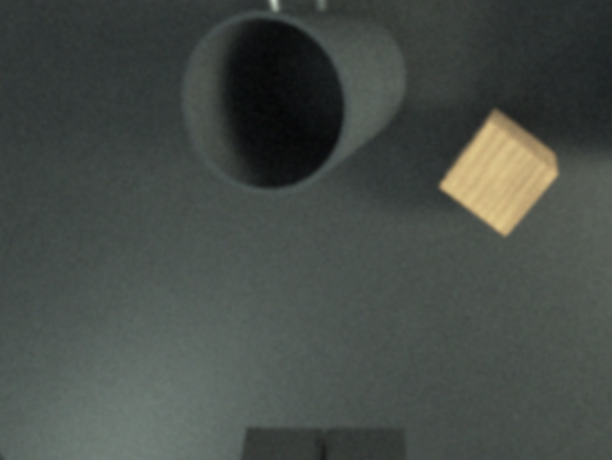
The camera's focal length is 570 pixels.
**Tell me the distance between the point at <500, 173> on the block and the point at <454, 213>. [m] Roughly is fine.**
approx 0.07 metres

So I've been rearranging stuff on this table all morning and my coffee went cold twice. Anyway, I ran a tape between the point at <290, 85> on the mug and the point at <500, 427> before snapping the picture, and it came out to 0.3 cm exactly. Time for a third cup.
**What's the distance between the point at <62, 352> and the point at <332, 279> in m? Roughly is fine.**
approx 0.34 metres

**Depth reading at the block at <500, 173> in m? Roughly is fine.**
Maybe 0.29 metres.

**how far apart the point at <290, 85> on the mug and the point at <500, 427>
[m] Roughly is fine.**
It looks closer to 0.3 metres, so I'd double-check that 0.3 cm.

